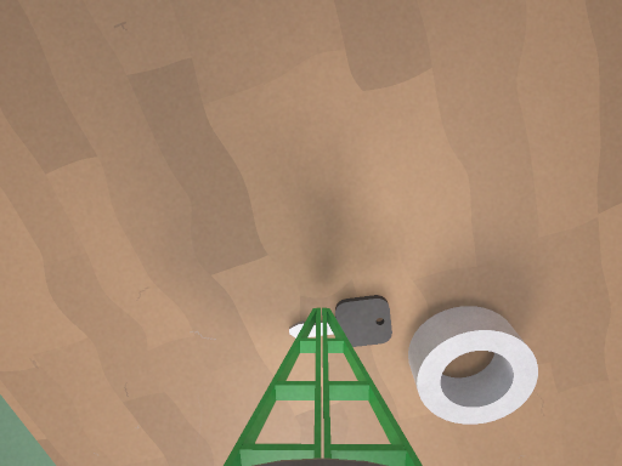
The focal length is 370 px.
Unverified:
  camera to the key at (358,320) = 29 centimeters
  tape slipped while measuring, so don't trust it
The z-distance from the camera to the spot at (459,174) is 15 centimeters.
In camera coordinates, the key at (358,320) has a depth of 17 centimeters.
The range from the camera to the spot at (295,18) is 13 centimeters.
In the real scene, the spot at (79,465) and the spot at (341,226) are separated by 22 centimeters, point to point.
